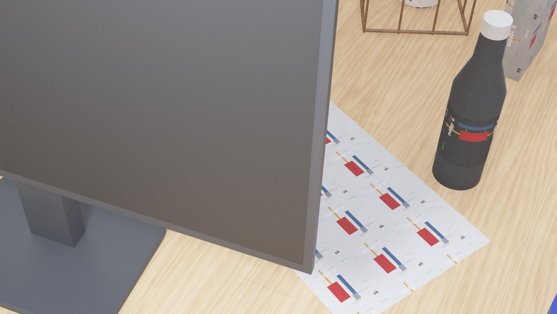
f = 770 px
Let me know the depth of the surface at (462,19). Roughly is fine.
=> Along the camera's viewing axis, the surface at (462,19) is 47 inches out.
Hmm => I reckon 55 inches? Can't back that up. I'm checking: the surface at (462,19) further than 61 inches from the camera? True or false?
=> False
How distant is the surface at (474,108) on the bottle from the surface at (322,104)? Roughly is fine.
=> A straight line from the surface at (474,108) on the bottle to the surface at (322,104) would be 13 inches long.
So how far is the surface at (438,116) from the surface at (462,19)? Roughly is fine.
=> The distance from the surface at (438,116) to the surface at (462,19) is 9 inches.
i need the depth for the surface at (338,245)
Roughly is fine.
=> In camera coordinates, the surface at (338,245) has a depth of 35 inches.
